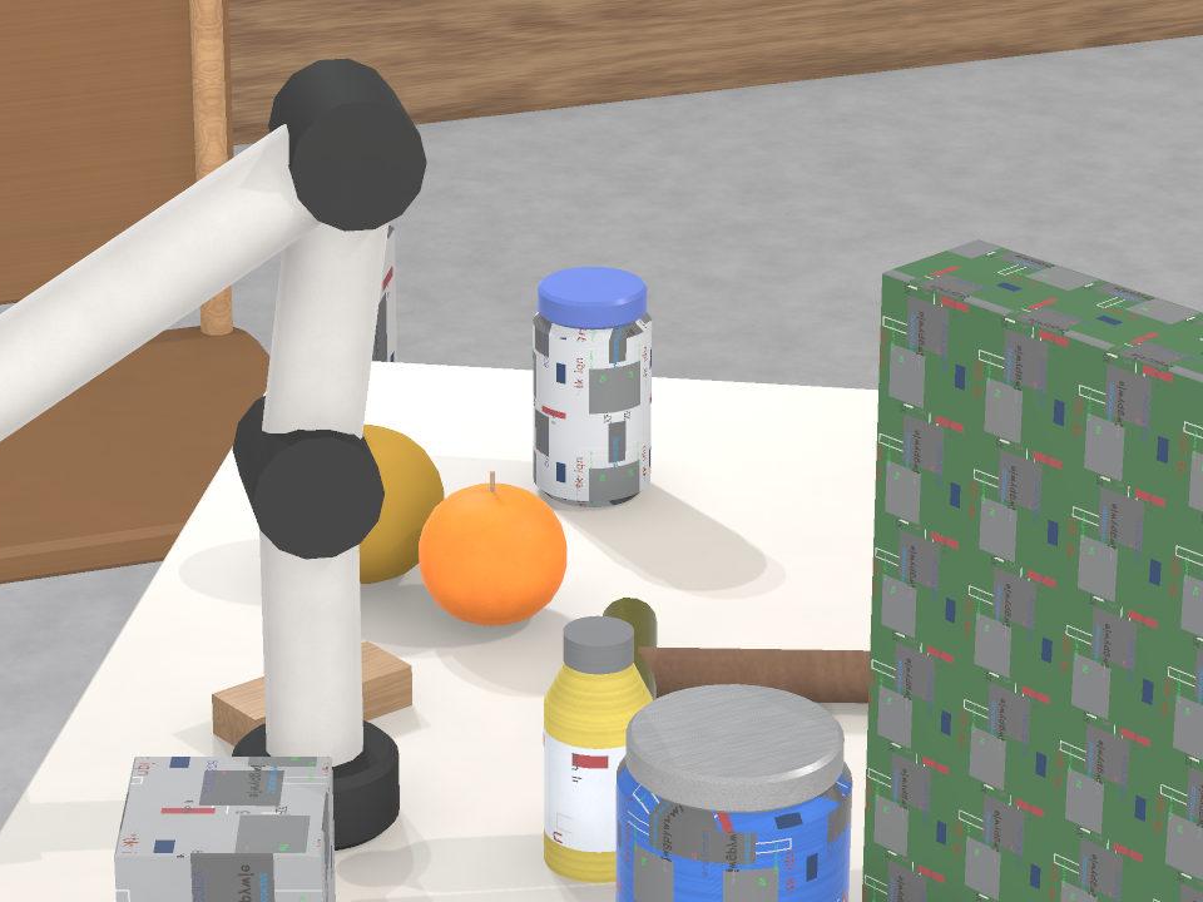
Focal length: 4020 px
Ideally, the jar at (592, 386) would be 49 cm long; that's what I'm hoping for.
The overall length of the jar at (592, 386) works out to 12 cm.
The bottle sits 169 cm from the camera.
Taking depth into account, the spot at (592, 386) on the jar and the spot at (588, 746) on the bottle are 39 cm apart.
